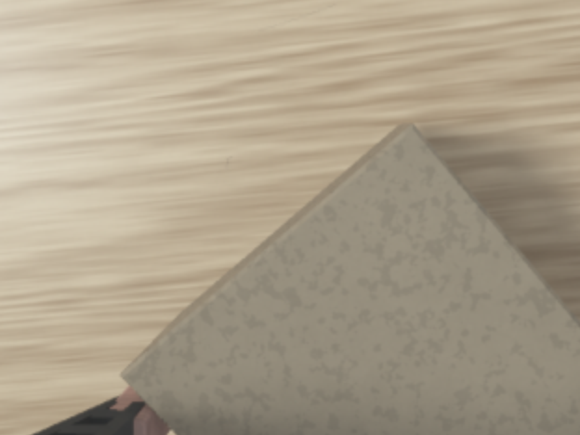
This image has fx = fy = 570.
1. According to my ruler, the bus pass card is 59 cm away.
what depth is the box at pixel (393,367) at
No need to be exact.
~11 cm
